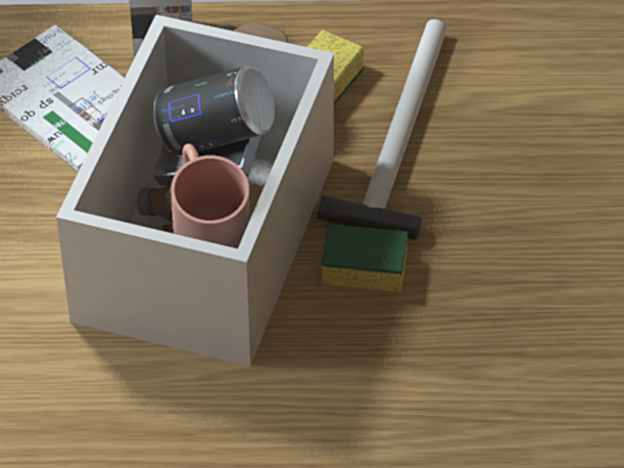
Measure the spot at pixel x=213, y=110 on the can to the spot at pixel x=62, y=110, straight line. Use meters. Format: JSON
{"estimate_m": 0.3}
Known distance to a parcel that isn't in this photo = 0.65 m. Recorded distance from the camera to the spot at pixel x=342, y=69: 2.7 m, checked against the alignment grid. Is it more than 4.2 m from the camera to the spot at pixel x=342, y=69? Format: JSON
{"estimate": false}
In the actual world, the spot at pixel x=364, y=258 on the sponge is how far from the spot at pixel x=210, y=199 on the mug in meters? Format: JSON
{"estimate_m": 0.2}
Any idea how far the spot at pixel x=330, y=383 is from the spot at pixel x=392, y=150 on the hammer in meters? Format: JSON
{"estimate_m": 0.3}
